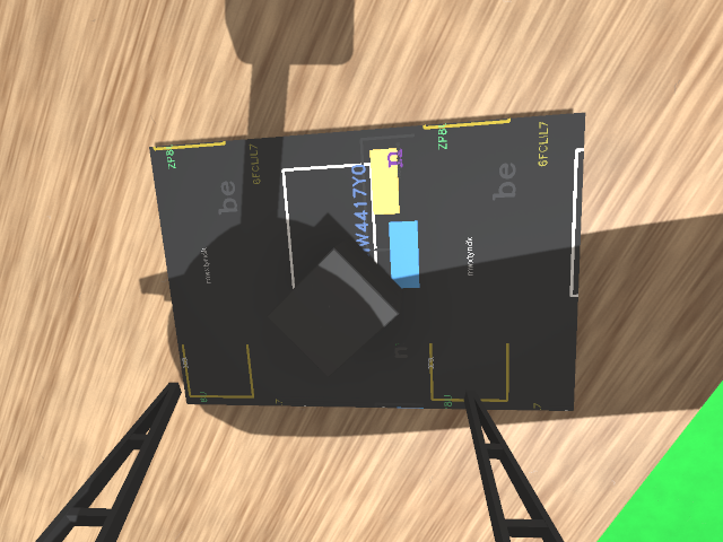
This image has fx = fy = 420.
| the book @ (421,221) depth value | 7.7 in. |
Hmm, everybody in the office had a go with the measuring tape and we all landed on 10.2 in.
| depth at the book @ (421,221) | 10.2 in. |
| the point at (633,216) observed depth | 10 in. |
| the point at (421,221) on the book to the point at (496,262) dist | 2 in. |
